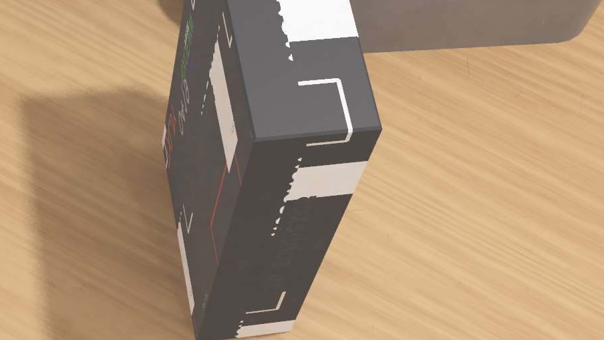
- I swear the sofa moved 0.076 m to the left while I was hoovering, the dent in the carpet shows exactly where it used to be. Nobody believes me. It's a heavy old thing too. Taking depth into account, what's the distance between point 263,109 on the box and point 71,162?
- Straight line: 0.187 m.
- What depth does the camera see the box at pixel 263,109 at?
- Around 0.374 m.
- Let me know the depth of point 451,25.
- Point 451,25 sits about 0.58 m away.
